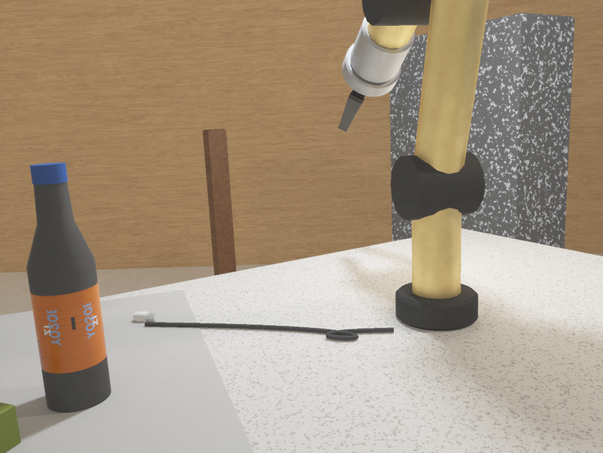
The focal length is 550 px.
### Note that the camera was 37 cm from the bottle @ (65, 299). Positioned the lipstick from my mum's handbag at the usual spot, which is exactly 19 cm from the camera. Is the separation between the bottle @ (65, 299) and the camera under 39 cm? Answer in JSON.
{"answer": true}

